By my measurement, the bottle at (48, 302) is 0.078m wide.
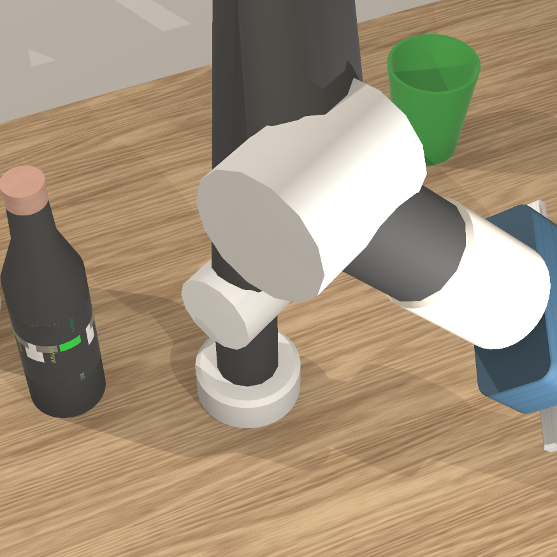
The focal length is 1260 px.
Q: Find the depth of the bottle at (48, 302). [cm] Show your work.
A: Physical span ≈ 7.8 cm (given)
Endpoints: (5, 299), (87, 283)
Span in the image = √((87 − 5)² + (299 − 283)²) = 84 px
Distance from the camera = focal length × physical span / span in the image = 1260 × 7.8 / 84 = 117.0 cm
